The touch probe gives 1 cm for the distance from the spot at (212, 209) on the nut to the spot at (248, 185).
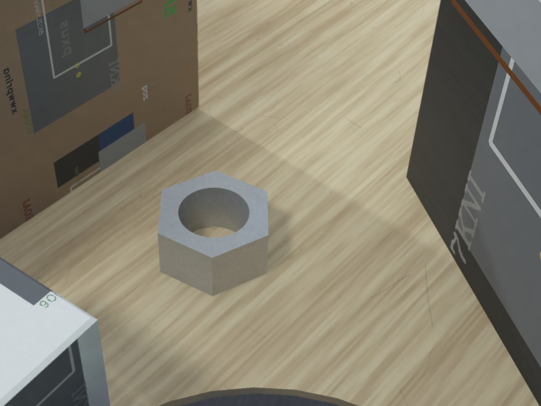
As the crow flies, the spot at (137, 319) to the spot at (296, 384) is 3 cm.
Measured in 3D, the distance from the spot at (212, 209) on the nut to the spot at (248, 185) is 1 cm.
